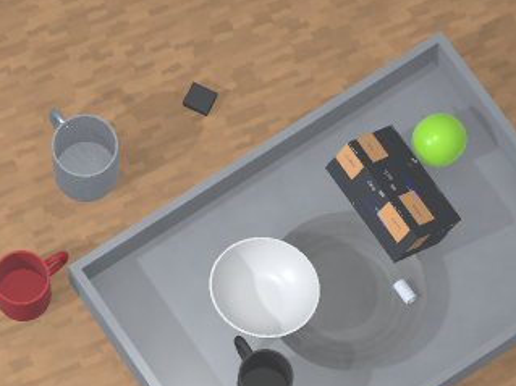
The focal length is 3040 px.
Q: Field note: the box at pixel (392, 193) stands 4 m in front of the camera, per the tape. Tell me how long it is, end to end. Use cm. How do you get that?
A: Distance ≈ 400.0 cm (given)
Opposite edges: (354, 140), (431, 246)
Apparent size = sqrt((431 - 354)^2 + (246 - 140)^2) = 131 px
True size = distance * apparent size / focal length = 400.0 * 131 / 3040 = 17.2 cm
